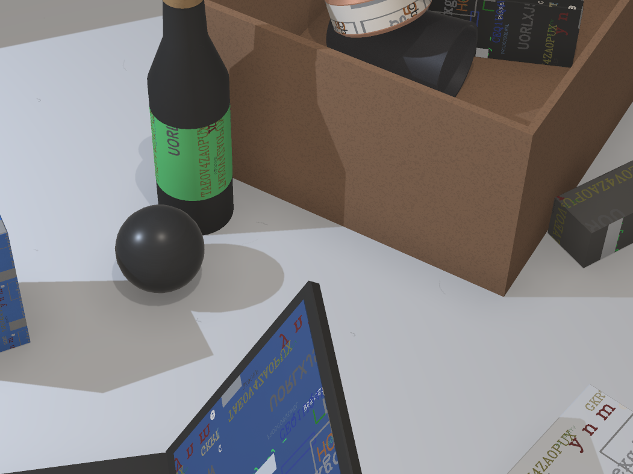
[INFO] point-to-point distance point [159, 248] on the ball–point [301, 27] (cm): 33.6
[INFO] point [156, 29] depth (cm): 129.7
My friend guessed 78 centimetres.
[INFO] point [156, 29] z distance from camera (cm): 129.7
